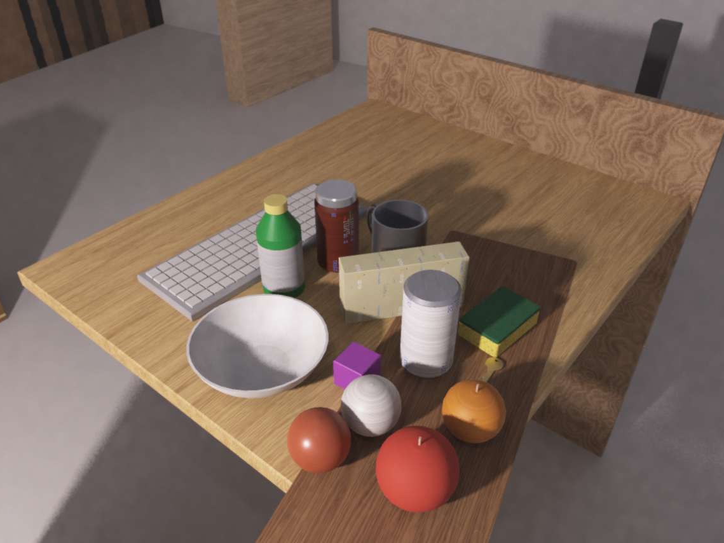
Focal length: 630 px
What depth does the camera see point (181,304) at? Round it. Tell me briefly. It's 86 centimetres away.
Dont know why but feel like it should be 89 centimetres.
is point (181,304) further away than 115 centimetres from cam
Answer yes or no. no
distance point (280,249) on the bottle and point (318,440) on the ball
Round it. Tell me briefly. Around 29 centimetres.
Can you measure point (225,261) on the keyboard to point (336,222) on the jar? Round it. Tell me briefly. Just about 18 centimetres.
